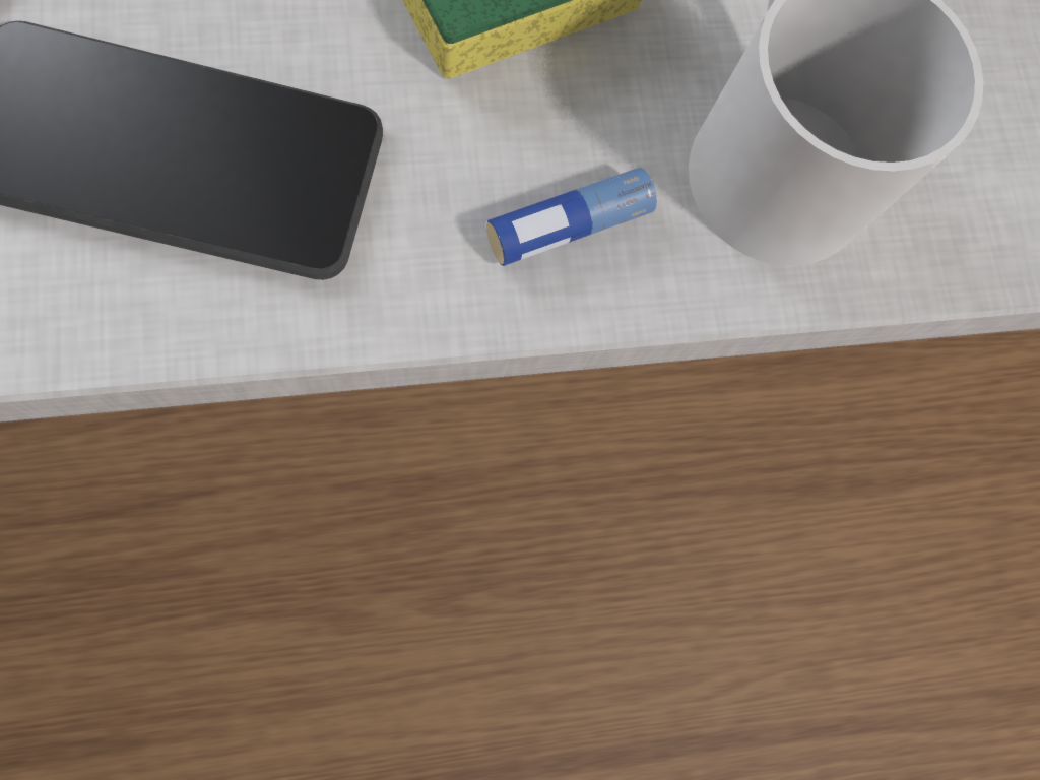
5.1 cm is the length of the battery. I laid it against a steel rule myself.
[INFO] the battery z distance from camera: 26.1 cm.
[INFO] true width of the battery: 1.4 cm.
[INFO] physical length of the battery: 5.1 cm.
